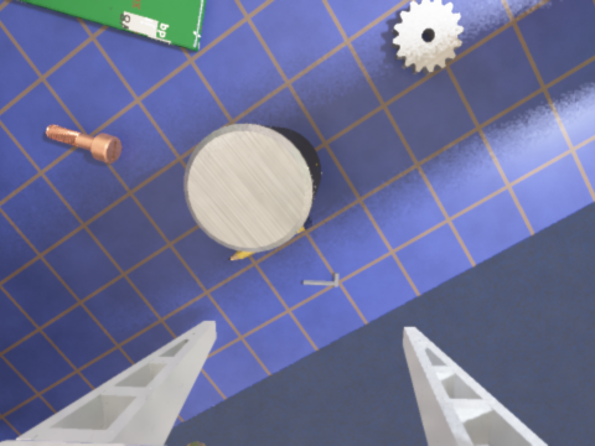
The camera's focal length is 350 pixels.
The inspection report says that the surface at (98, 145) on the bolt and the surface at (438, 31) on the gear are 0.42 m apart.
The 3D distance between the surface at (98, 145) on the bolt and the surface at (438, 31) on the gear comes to 0.42 m.
